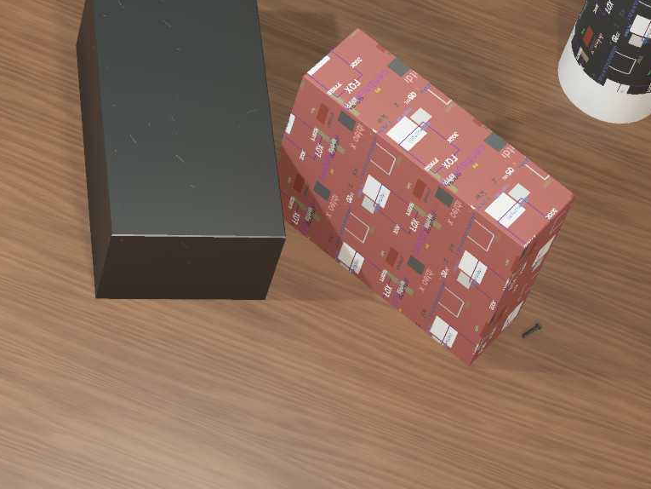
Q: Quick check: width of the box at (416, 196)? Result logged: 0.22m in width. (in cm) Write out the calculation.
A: Actual size ≈ 22.0 cm (from the question)
No estimate is needed, so the answer is 22.0 cm.
